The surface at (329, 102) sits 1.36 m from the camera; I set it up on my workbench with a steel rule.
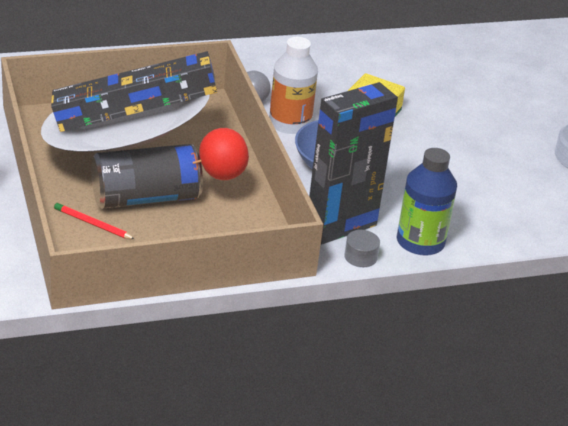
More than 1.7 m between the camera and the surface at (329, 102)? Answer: No.
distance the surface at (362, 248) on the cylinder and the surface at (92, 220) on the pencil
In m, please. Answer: 0.29 m
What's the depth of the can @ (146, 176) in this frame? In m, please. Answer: That's 1.43 m.
